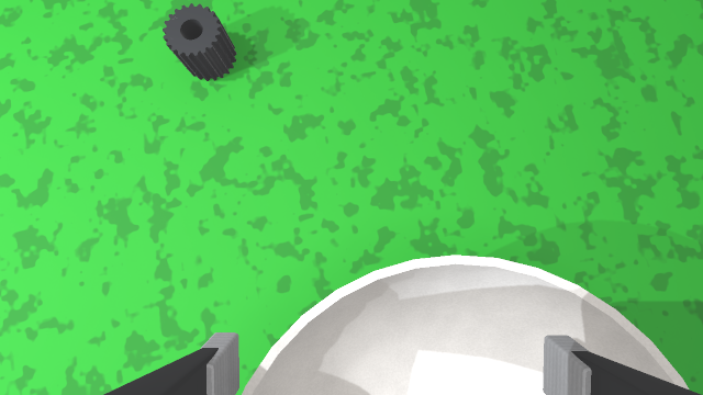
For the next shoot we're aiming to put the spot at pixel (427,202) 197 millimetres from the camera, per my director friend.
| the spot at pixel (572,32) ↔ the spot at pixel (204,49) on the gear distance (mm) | 175 |
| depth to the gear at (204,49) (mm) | 162 |
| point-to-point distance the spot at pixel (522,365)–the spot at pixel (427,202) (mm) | 77 |
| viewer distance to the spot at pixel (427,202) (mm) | 172 |
